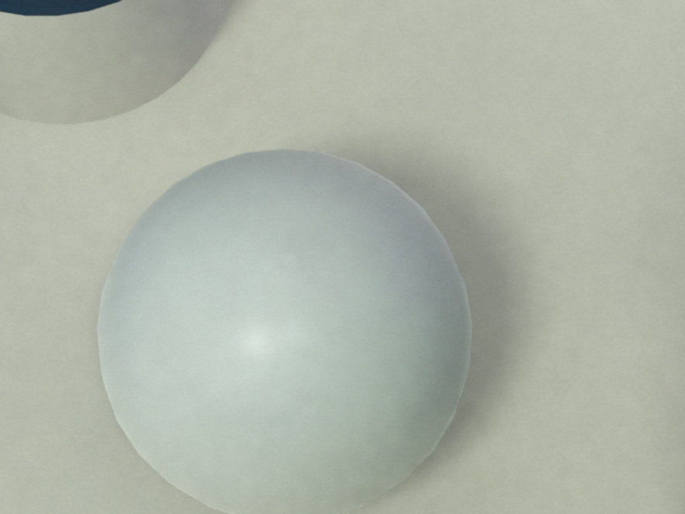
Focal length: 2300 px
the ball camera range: 0.339 m
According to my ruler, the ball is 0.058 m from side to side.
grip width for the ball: 0.058 m
